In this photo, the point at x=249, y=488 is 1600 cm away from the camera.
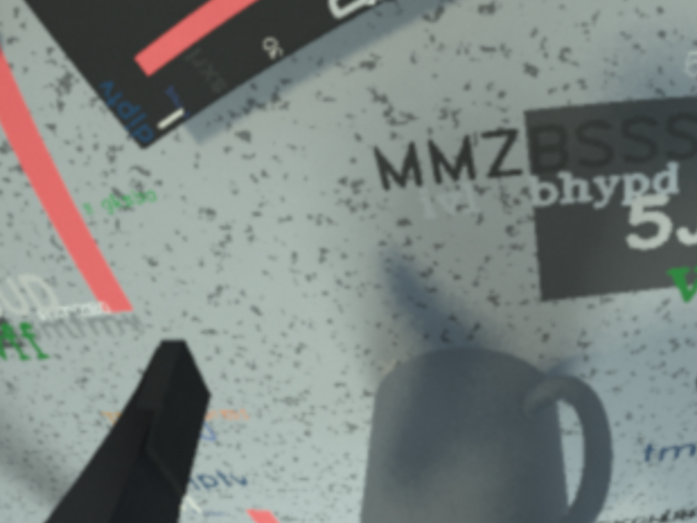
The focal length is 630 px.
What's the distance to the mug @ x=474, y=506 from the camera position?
19.9 cm
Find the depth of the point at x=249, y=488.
Roughly 35.6 cm. The 1600 cm figure must have the wrong number or unit.
